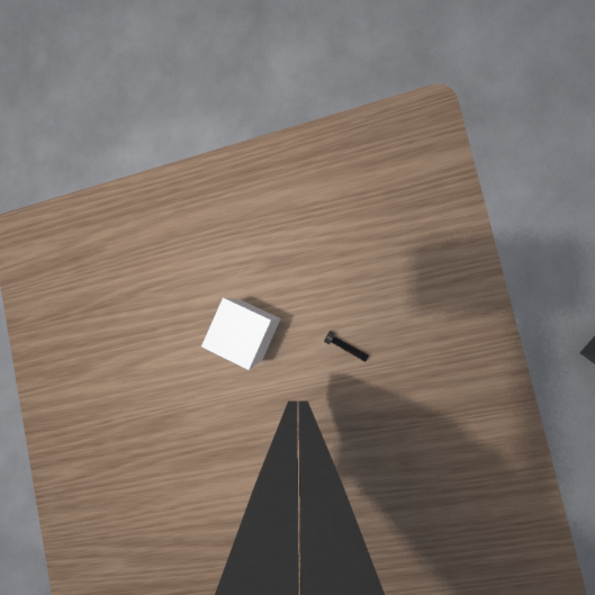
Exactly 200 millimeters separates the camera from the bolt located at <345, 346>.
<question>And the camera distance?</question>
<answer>According to the information above, 200 millimeters.</answer>
